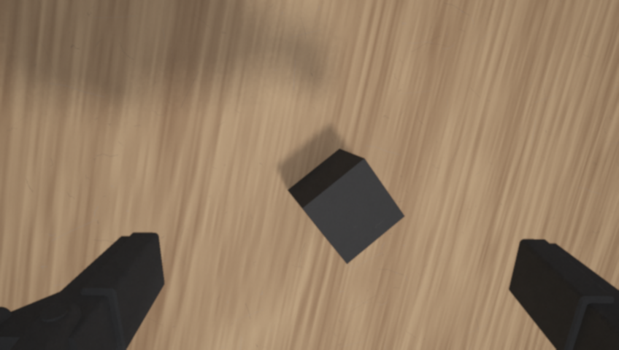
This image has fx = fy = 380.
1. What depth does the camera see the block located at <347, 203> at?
21.4 cm.
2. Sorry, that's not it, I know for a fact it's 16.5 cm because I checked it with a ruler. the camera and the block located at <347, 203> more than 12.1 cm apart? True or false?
True.
